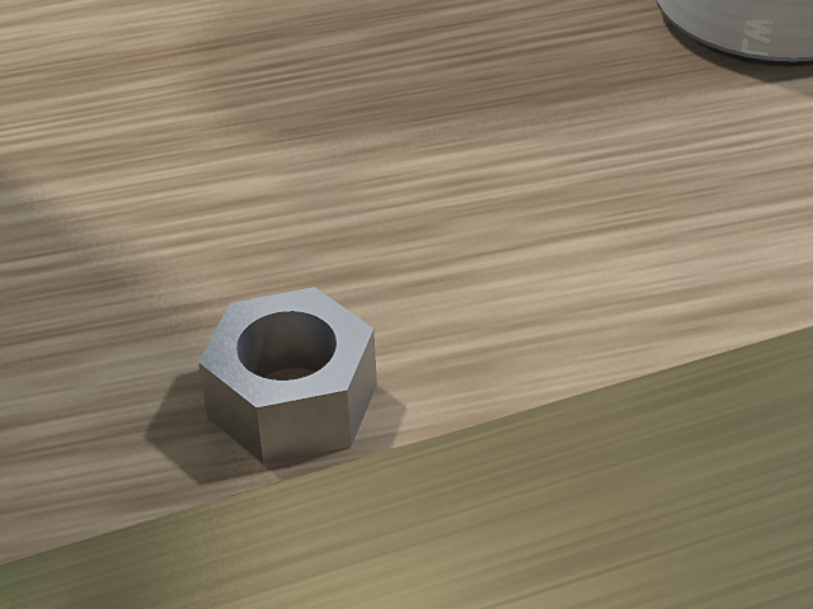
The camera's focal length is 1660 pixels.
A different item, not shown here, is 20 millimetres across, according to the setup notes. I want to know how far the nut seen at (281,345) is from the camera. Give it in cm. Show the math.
Actual size ≈ 2.9 cm
Edges: (203, 391), (375, 359)
Apparent size = sqrt((375 - 203)^2 + (391 - 359)^2) = 175 px
Distance from the camera = focal length * actual size / apparent size = 1660 * 2.9 / 175 = 27.5 cm
